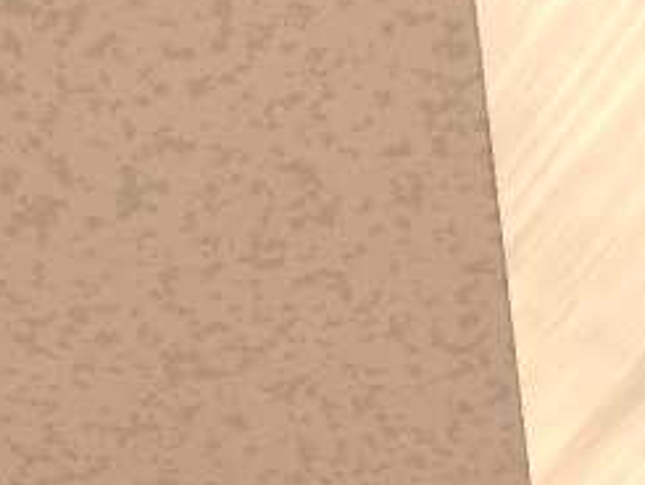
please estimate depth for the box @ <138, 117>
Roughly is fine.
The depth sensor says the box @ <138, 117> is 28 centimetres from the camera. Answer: 28 centimetres
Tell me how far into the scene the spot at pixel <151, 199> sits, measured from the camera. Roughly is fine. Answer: ~30 centimetres
